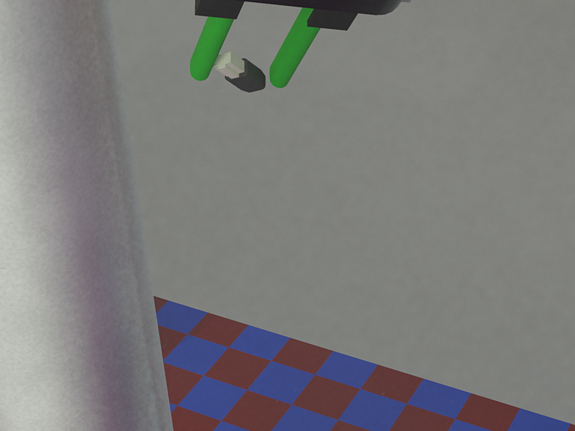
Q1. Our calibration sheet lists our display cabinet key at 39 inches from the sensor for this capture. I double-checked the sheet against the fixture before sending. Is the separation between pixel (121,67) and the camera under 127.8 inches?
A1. Yes.

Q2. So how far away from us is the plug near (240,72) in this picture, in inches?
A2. Around 28.2 inches.

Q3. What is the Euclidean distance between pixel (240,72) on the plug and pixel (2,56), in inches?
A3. Around 19.6 inches.

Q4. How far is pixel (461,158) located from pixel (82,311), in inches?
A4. Around 86.3 inches.

